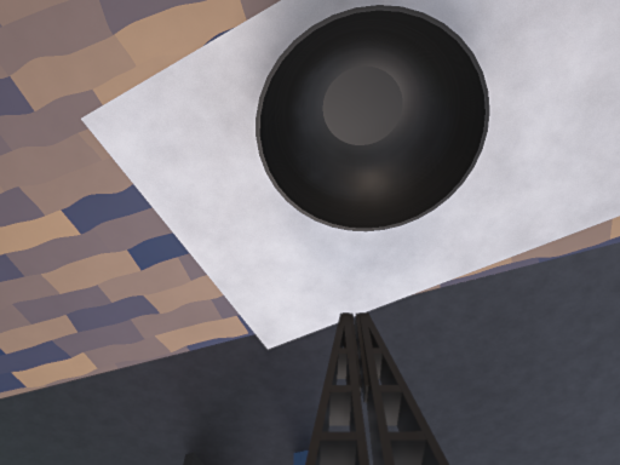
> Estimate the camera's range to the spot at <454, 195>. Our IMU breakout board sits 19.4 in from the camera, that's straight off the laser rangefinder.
16.5 in
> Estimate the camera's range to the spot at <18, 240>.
17.4 in
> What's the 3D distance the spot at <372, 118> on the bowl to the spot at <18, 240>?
14.1 in
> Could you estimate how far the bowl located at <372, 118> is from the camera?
14.7 in
